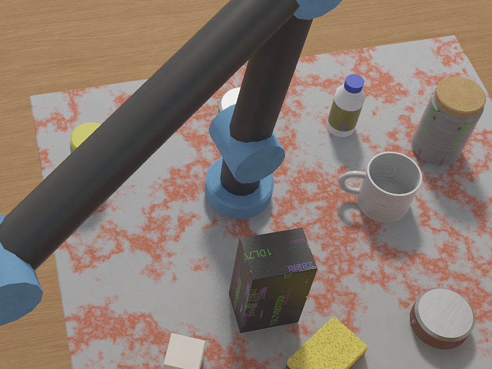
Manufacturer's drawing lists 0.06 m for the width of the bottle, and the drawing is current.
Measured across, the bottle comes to 0.06 m.
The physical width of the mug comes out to 0.14 m.
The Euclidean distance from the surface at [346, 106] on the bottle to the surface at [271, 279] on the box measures 0.511 m.
